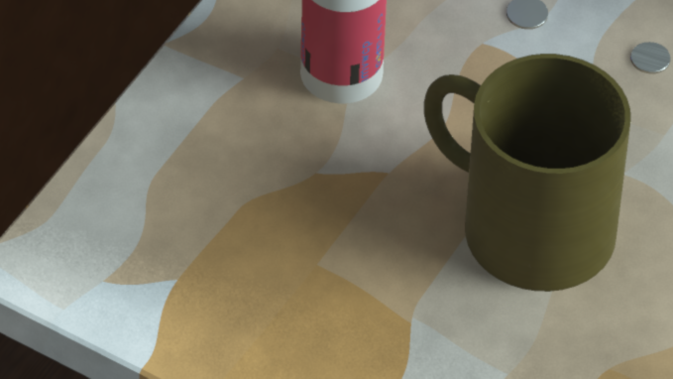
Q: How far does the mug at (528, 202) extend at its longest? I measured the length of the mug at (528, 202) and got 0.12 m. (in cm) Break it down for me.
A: Actual size ≈ 12.0 cm (from the question)
So the length is 12.0 cm.
